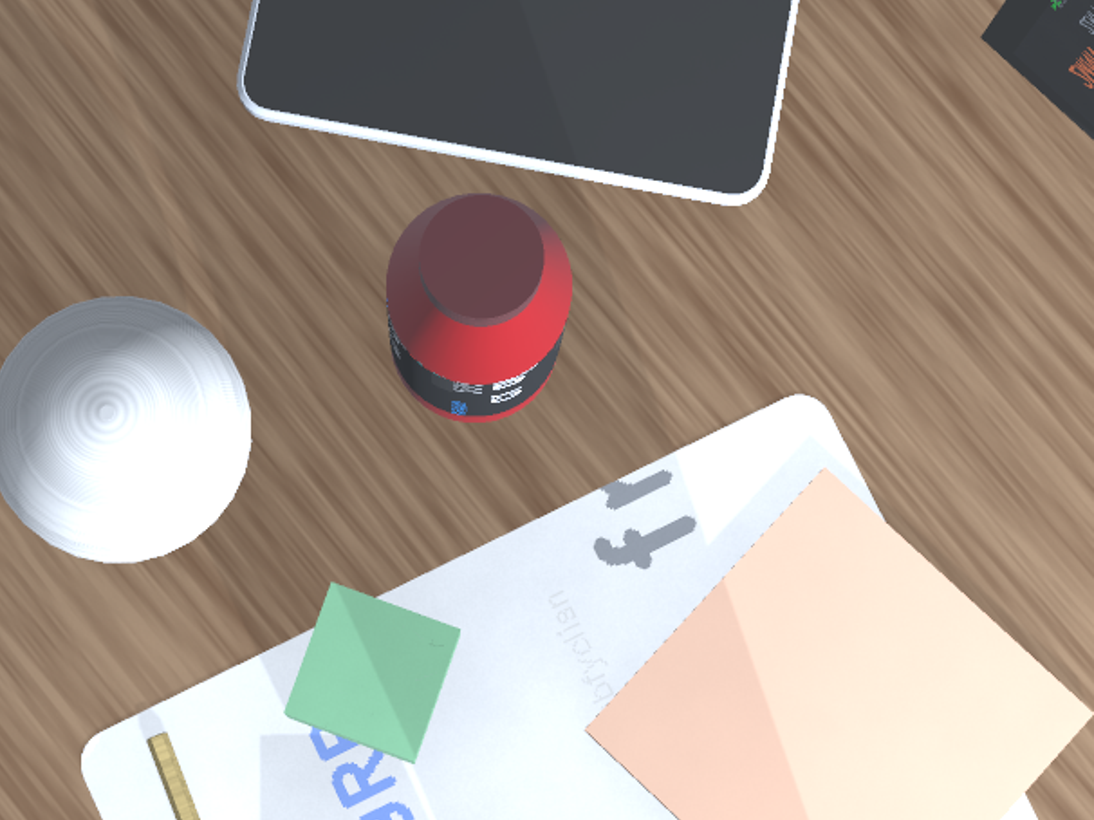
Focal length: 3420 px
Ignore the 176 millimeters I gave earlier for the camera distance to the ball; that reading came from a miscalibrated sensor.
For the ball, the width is 69 millimeters.
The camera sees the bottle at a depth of 814 millimeters.
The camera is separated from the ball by 875 millimeters.
